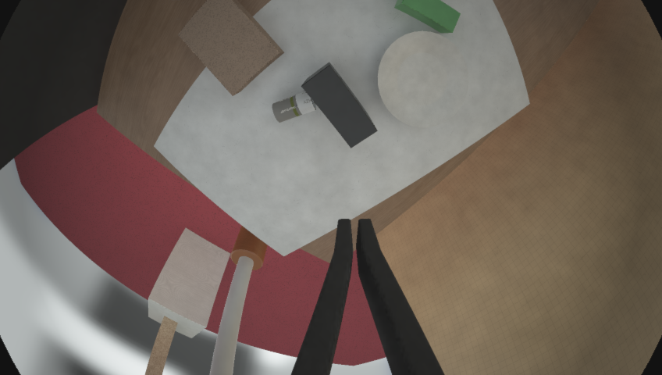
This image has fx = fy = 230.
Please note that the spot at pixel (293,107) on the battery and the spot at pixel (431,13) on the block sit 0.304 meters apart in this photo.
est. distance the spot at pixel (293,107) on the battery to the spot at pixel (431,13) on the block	0.304 meters.
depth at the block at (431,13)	0.277 meters.
